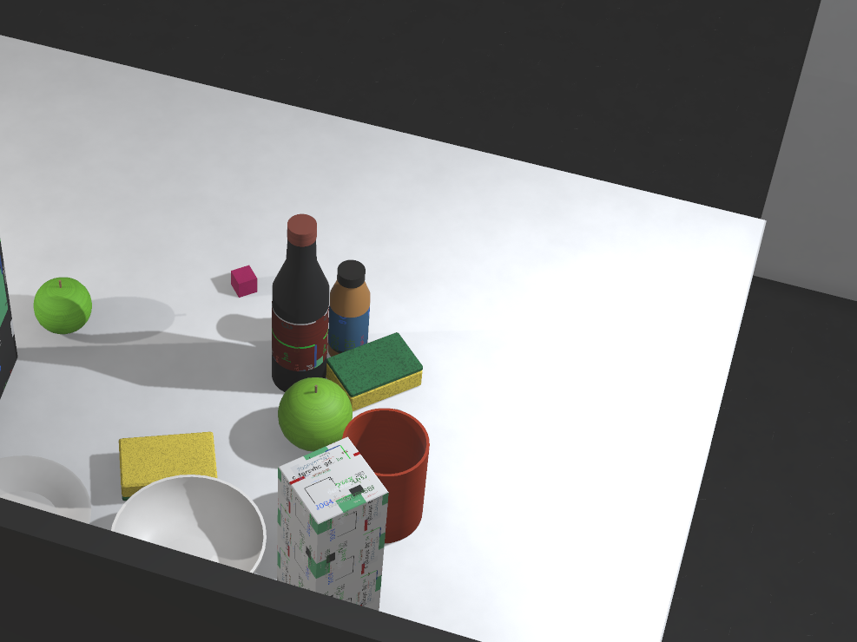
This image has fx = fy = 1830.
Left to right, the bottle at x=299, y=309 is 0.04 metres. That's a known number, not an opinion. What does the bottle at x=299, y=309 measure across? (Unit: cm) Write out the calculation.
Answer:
Actual size ≈ 4.0 cm, as given
There's nothing to calculate: the width is 4.0 cm.
